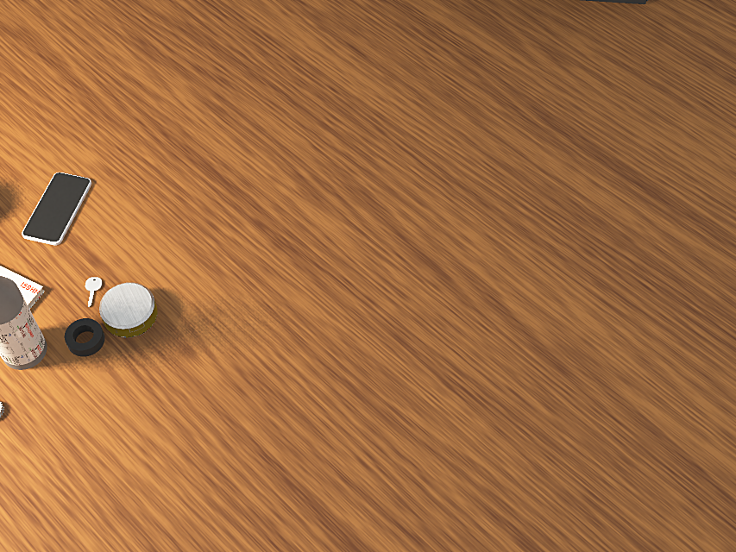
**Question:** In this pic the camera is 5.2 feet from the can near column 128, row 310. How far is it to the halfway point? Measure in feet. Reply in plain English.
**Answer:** That would be 2.6 feet.

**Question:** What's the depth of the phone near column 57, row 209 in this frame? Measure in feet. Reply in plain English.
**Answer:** The camera is 5.7 feet from the phone near column 57, row 209.

